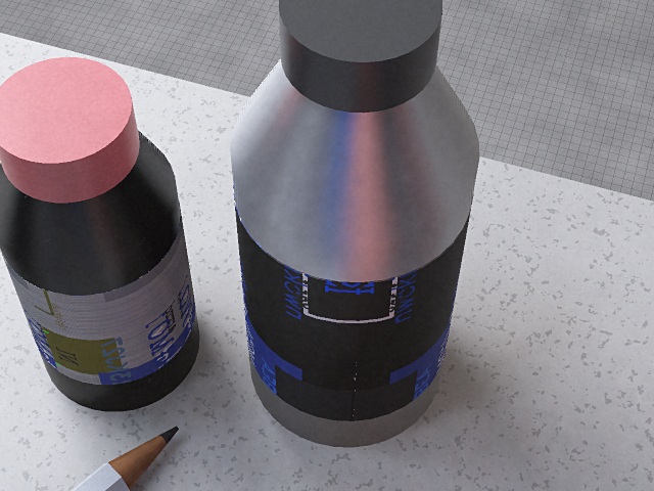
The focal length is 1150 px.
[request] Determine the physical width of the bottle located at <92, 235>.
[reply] 4.1 centimeters
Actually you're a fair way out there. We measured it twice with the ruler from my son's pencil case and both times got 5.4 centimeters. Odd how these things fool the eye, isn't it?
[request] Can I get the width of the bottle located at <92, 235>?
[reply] 5.4 centimeters
